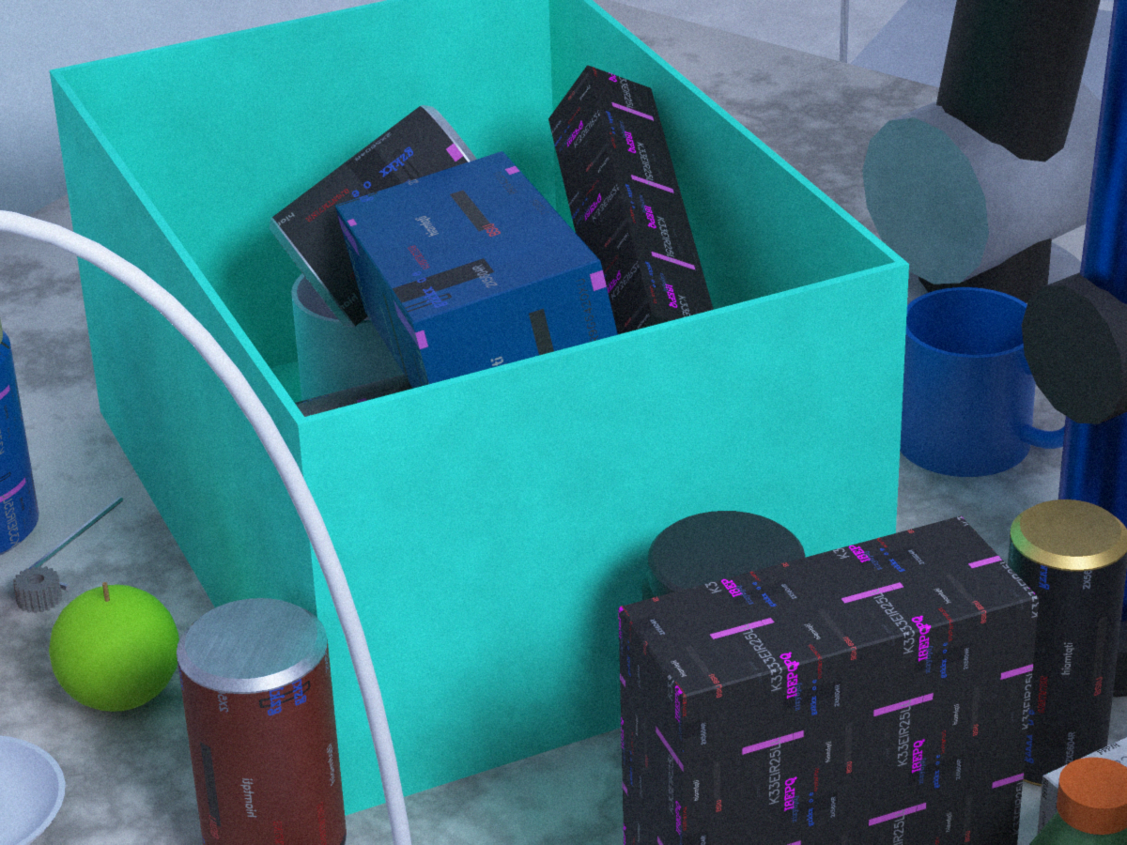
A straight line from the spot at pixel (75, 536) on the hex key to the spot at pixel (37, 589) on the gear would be 2.6 inches long.
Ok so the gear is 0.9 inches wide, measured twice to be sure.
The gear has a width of 0.9 inches.
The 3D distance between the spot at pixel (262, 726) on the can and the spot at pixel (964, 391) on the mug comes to 18.8 inches.
